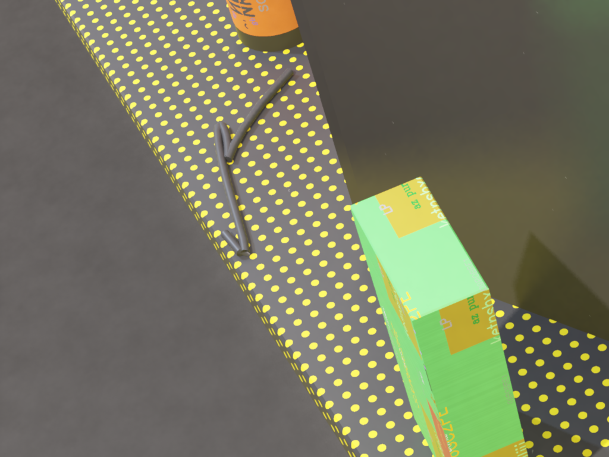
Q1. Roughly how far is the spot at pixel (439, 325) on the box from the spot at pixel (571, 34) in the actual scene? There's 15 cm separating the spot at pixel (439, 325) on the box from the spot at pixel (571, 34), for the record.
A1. 15 cm

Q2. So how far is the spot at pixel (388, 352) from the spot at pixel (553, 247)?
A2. 12.4 cm

